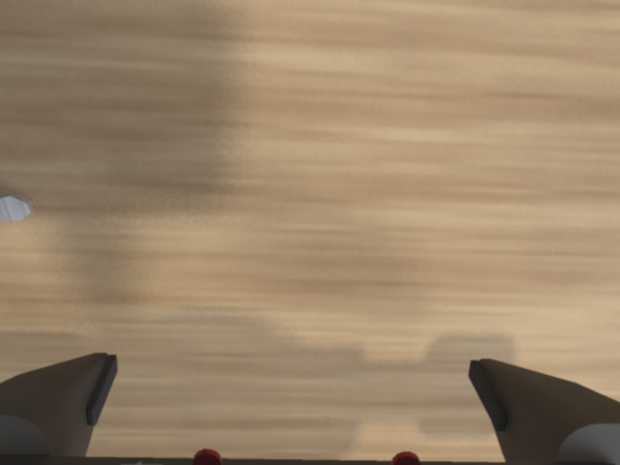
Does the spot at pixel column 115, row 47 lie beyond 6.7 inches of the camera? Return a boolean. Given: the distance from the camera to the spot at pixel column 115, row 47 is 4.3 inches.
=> false
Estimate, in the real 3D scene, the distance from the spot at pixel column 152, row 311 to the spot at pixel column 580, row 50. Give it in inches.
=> 3.8 inches
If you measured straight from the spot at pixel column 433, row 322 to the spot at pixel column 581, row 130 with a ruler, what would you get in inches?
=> 1.9 inches
